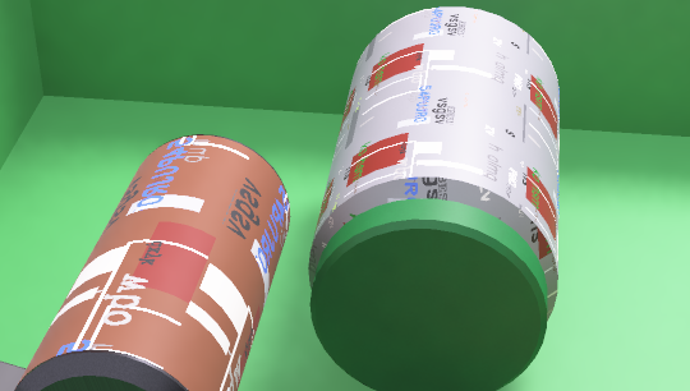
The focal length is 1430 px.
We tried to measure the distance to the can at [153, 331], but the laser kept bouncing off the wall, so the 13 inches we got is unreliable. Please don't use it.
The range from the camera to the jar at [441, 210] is 17 inches.
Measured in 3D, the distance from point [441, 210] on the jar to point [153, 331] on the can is 4.5 inches.
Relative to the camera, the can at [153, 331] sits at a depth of 14 inches.
